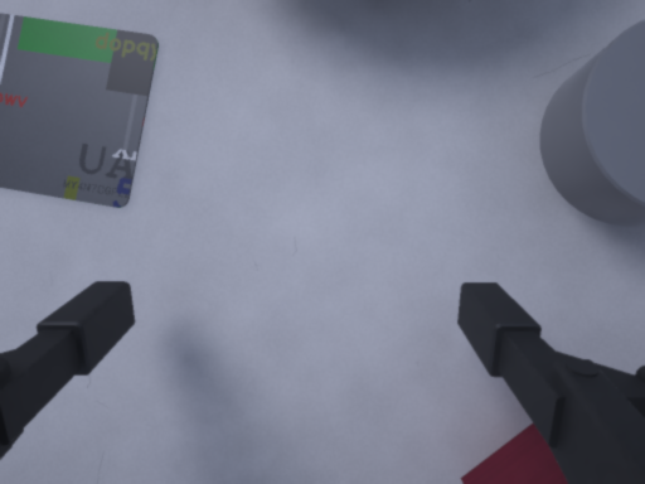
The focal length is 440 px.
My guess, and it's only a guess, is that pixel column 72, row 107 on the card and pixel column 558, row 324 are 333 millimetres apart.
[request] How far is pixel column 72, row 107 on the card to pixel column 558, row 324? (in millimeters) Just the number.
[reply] 157
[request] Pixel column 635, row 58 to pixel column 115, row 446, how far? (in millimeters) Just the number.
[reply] 171
